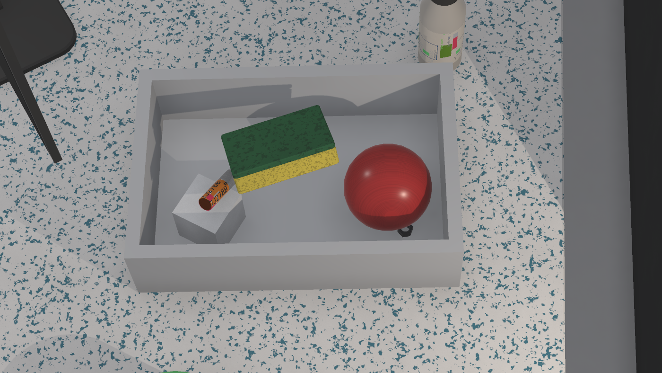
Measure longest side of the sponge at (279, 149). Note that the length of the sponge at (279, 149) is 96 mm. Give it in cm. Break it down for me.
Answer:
Real size ≈ 9.6 cm (from the question)
Answer: 9.6 cm
